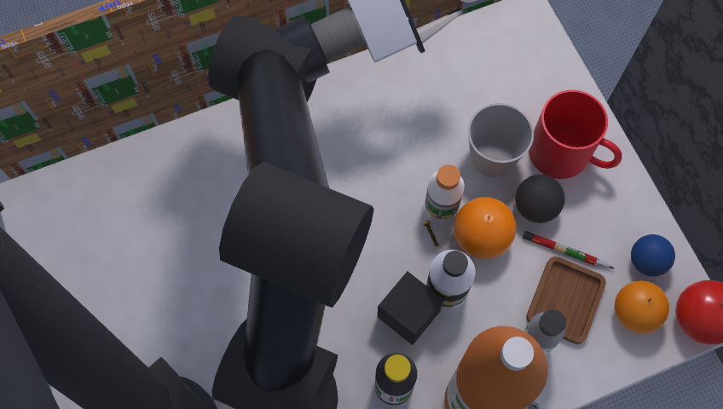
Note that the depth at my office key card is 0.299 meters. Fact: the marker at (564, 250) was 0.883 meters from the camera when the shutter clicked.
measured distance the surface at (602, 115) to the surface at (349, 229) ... 0.417 meters
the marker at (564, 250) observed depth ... 0.883 meters
